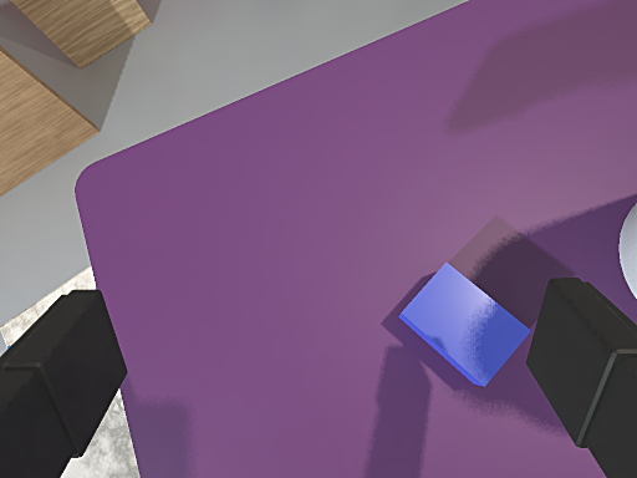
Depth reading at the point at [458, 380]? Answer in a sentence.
Along the camera's viewing axis, the point at [458, 380] is 0.161m out.

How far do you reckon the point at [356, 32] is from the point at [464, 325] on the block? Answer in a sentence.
Between the point at [464, 325] on the block and the point at [356, 32], the distance is 1.382m.

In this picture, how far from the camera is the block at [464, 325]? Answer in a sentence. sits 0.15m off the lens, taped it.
The camera is separated from the block at [464, 325] by 0.15m.

